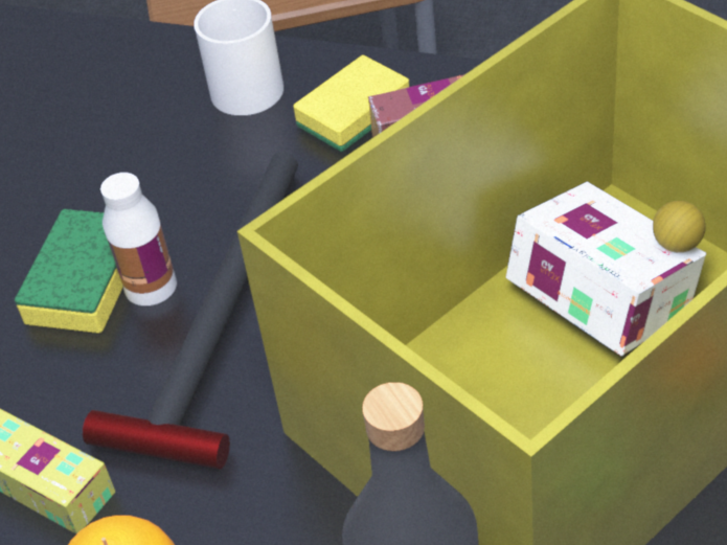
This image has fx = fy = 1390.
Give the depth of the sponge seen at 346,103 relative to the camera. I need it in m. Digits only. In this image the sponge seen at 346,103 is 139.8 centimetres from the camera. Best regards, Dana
1.398
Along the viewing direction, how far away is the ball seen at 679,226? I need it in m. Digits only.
1.128
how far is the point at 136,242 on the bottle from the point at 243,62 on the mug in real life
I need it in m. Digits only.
0.27
